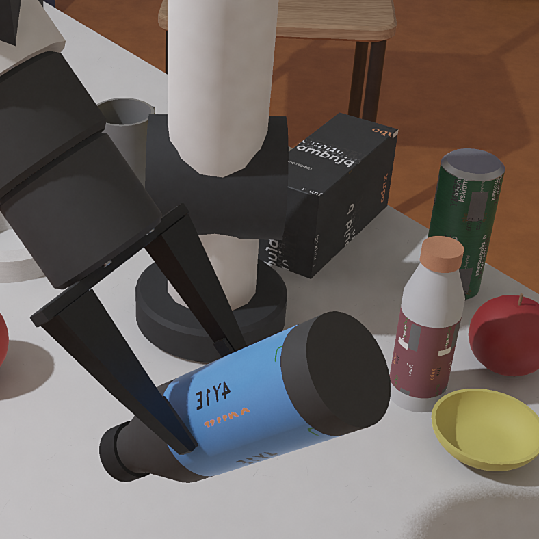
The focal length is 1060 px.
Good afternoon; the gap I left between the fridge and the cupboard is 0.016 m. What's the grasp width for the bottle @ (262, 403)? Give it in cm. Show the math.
Distance from the camera ≈ 47.3 cm
Endpoints: (225, 356), (260, 461)
Apparent span = √((260 - 225)² + (461 - 356)²) = 111 px
True span = distance from the camera · apparent span / focal length = 47.3 · 111 / 1060 = 5.0 cm
